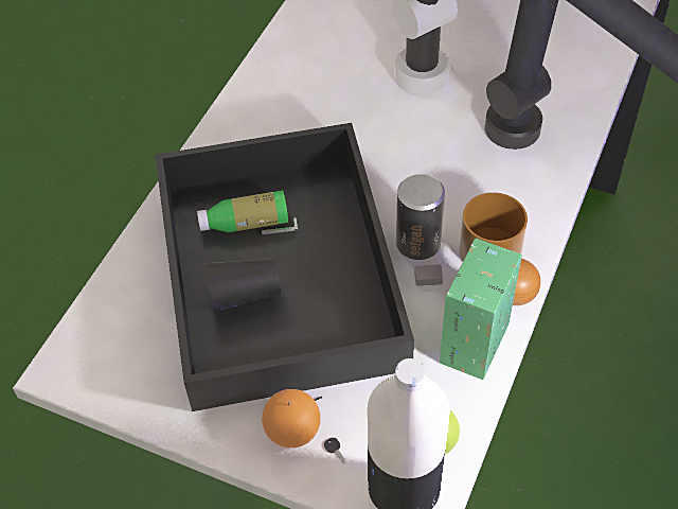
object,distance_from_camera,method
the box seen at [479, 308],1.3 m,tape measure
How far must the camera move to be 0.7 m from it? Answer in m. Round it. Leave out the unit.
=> 0.6
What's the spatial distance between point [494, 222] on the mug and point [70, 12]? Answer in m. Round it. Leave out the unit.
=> 1.9
